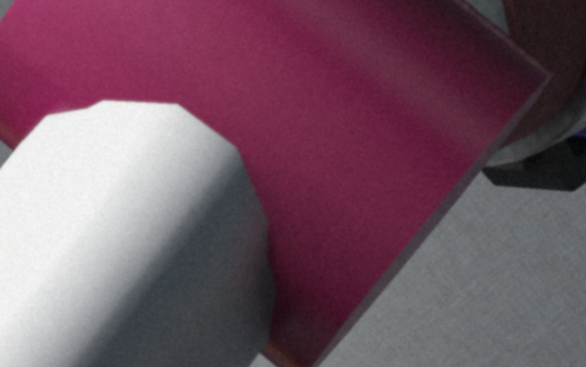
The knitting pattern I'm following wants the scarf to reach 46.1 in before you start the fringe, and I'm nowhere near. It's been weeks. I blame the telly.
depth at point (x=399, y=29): 23.3 in
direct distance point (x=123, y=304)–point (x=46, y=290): 0.6 in
